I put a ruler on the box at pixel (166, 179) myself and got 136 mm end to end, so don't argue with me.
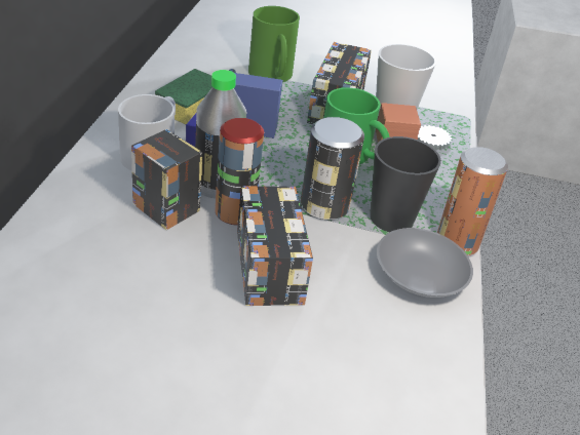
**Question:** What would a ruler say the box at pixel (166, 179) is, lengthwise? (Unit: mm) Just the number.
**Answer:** 136

